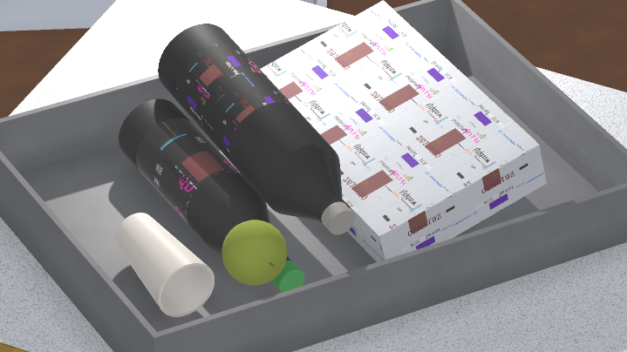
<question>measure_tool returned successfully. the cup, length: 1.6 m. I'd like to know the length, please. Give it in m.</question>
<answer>About 0.12 m, going by the photo. Is 1.6 m a typo?</answer>
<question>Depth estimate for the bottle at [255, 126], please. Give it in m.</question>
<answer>approx. 3.32 m</answer>
